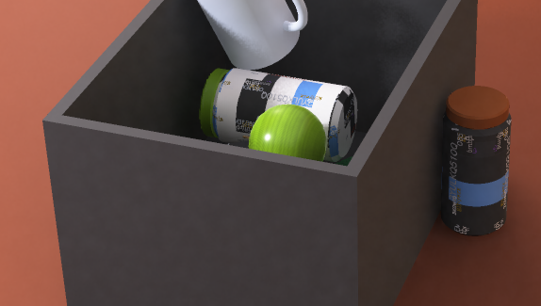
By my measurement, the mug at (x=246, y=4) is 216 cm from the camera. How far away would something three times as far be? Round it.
648 cm
